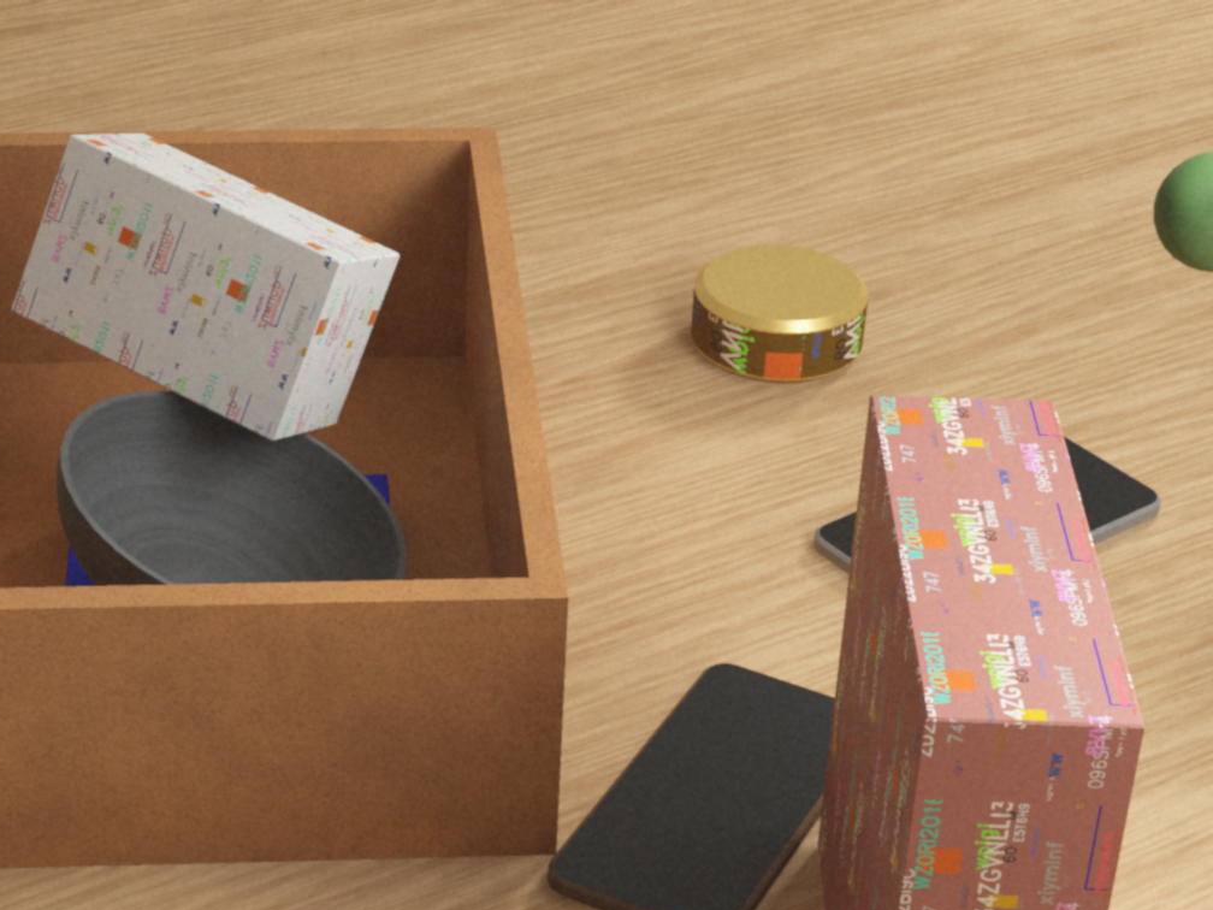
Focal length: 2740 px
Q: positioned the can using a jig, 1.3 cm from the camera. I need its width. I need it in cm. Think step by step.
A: 1.3 cm can't be right, so I'll go by the picture.
Distance from the camera ≈ 133.1 cm
Endpoints: (693, 307), (864, 320)
Size in pixels = √((864 - 693)² + (320 - 307)²) = 171 px
Real size = distance from the camera × size in pixels / focal length = 133.1 × 171 / 2740 = 8.3 cm
